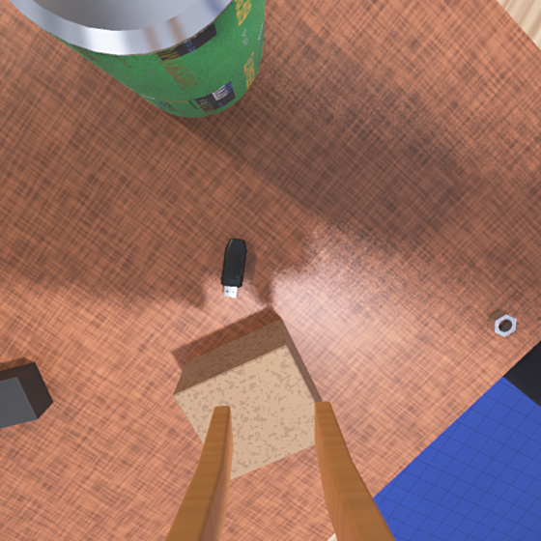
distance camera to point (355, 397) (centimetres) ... 24
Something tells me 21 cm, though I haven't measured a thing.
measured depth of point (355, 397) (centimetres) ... 24
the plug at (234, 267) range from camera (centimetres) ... 21
